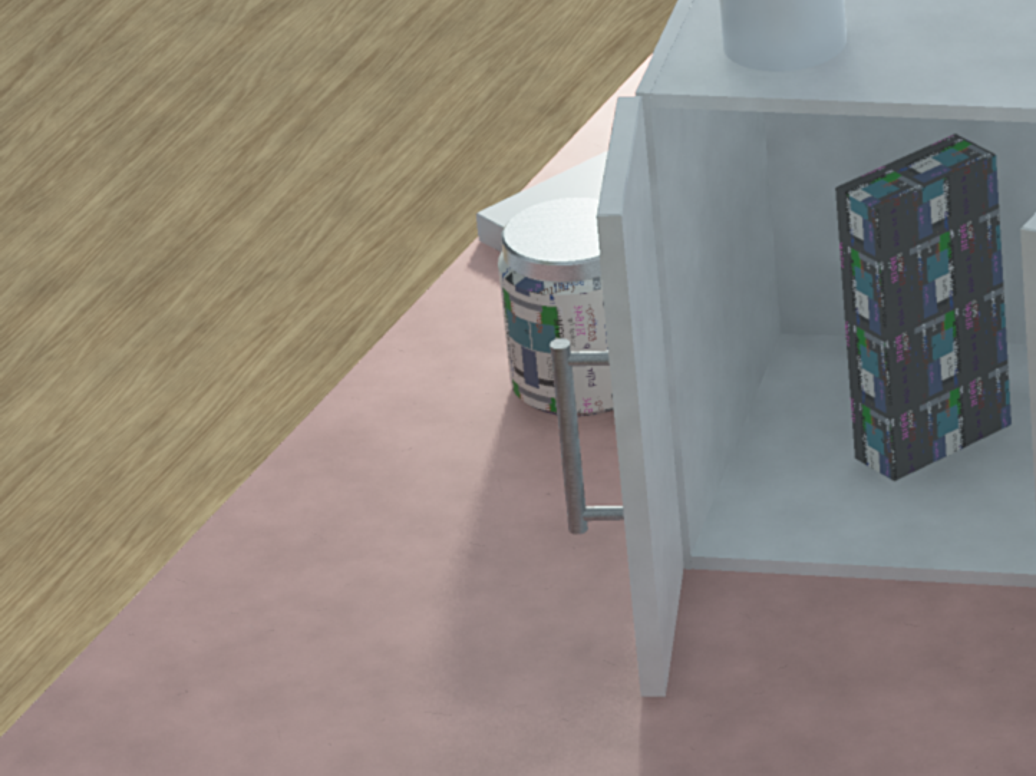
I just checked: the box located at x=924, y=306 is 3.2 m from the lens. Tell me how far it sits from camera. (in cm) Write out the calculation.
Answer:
Depth = 320.0 cm (your figure)
No estimate is needed, so the answer is 320.0 cm.
